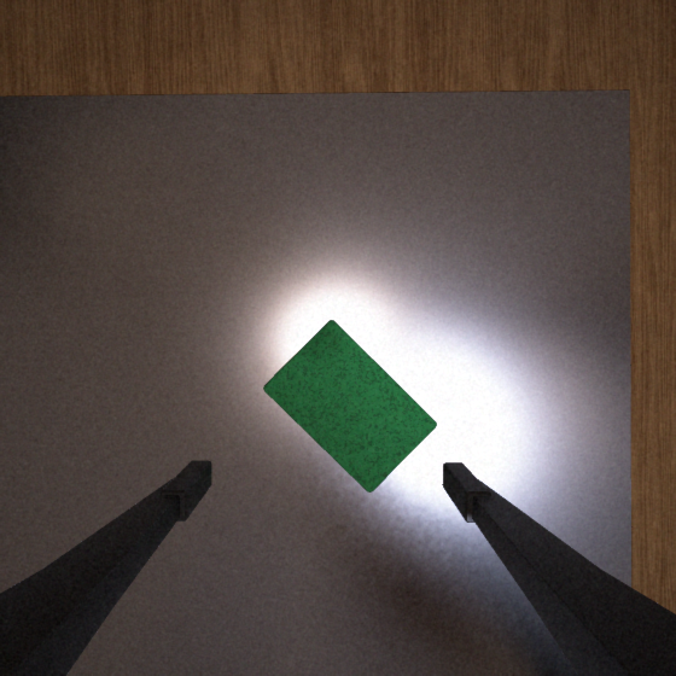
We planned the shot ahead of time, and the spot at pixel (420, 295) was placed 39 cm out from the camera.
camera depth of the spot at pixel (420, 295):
39 cm
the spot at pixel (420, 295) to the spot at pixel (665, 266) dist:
155.5 cm
